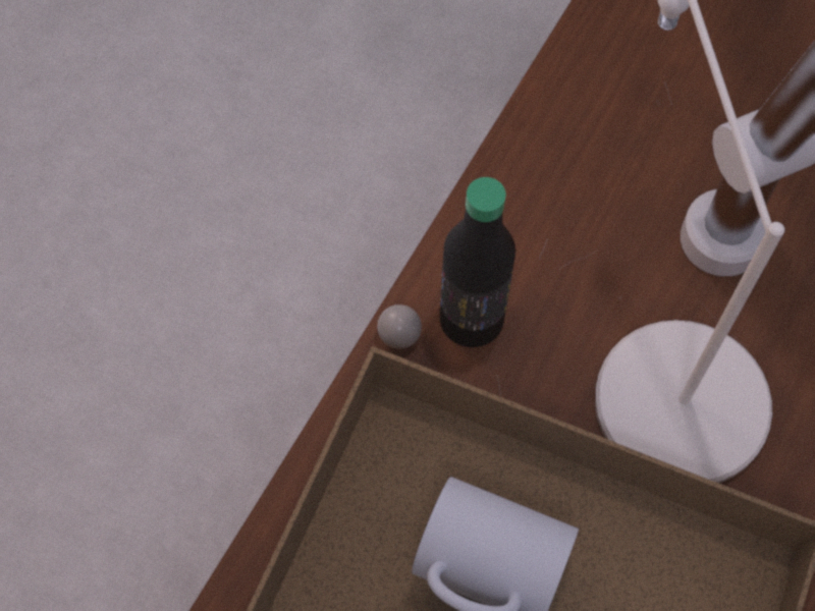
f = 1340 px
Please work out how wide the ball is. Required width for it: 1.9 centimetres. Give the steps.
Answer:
Depth ~ 119.6 cm
Edge pixels: (384, 342), (414, 311)
Size in pixels = sqrt((414 - 384)**2 + (342 - 311)**2) = 43 px
Physical size = depth * size in pixels / focal length = 119.6 * 43 / 1340 = 3.8 cm
